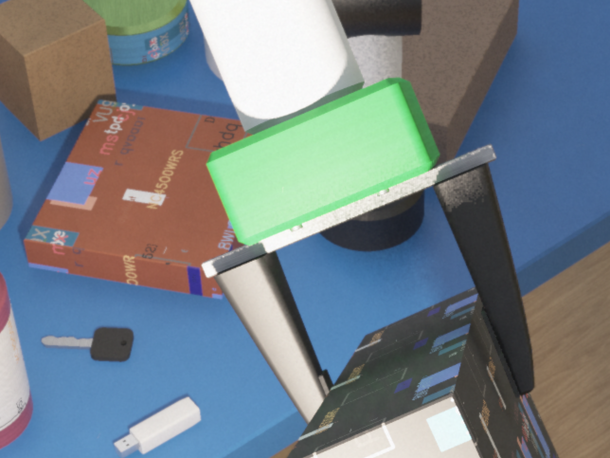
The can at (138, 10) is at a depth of 122 cm.
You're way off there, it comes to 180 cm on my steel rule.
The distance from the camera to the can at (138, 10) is 180 cm.
